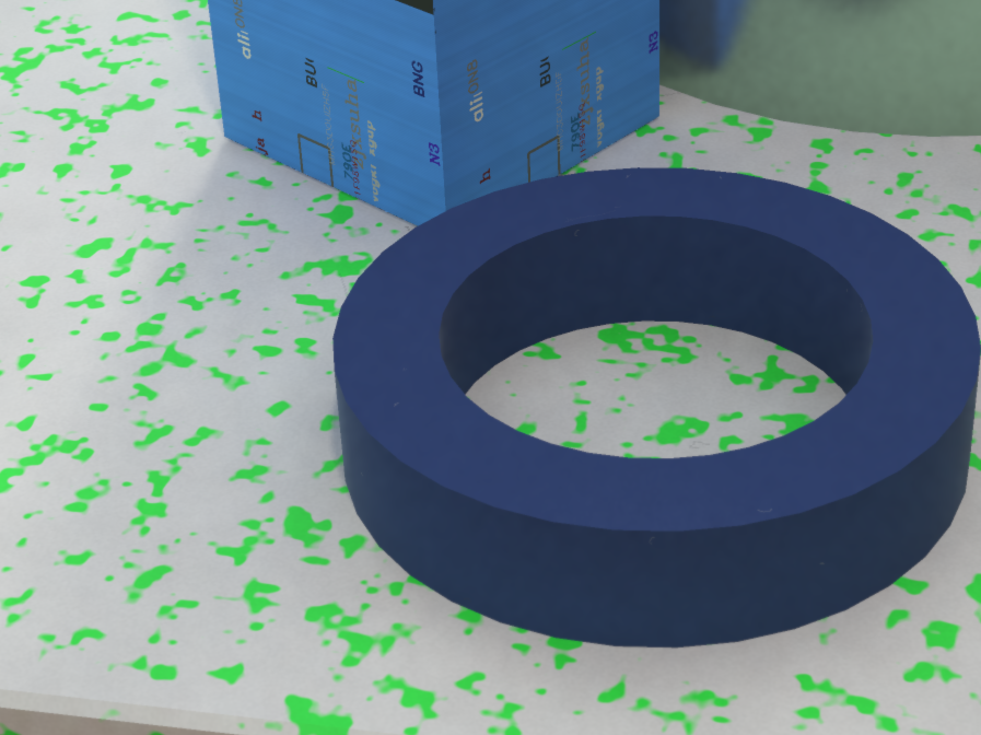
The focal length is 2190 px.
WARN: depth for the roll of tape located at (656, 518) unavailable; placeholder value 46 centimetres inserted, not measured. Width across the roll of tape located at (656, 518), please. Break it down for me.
Depth ≈ 36.6 cm
Edges: (338, 407), (974, 407)
Size in the image = 974 - 338 = 636 px
True size = depth * size in the image / focal length = 36.6 * 636 / 2190 = 10.6 cm
